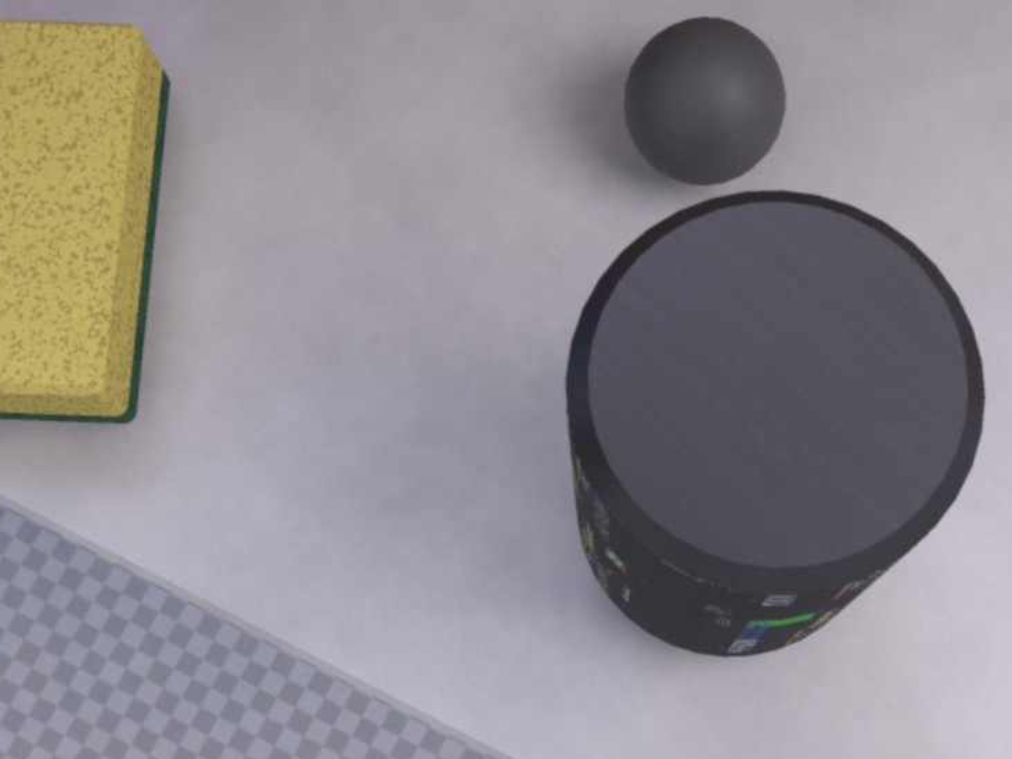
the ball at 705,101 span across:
0.038 meters
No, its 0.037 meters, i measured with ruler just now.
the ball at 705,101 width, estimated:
0.037 meters
